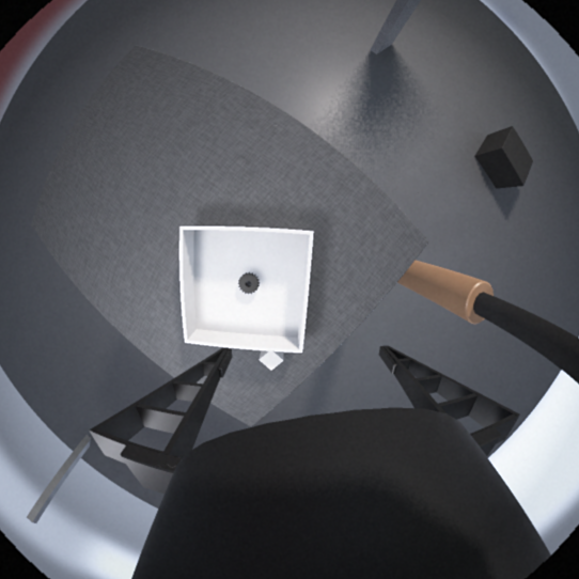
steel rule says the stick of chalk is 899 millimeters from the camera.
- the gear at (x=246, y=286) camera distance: 344 millimeters
